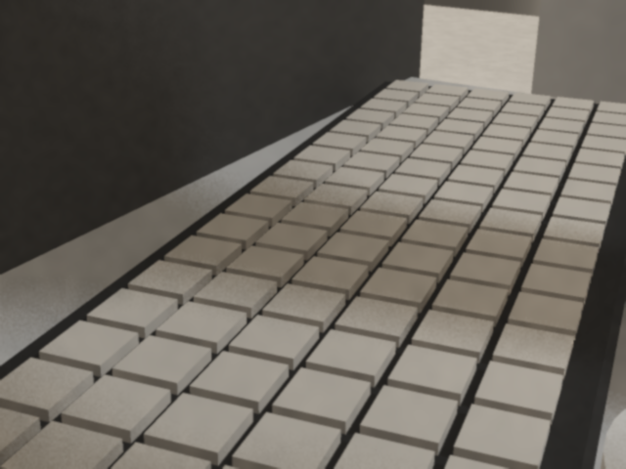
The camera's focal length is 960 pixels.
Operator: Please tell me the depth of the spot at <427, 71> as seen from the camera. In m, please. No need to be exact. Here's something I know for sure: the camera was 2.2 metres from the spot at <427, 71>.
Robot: 2.2
